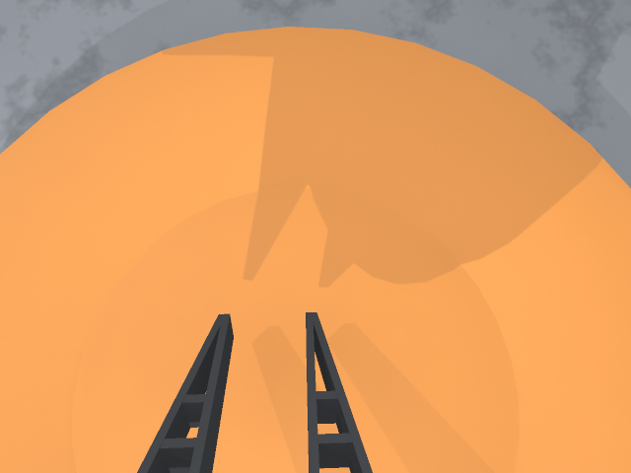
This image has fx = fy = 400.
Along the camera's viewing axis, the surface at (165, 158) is 135 mm out.
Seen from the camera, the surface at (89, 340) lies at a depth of 132 mm.
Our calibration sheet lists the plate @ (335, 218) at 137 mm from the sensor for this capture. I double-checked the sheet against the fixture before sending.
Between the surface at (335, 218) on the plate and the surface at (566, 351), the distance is 83 mm.
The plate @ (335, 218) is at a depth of 137 mm.
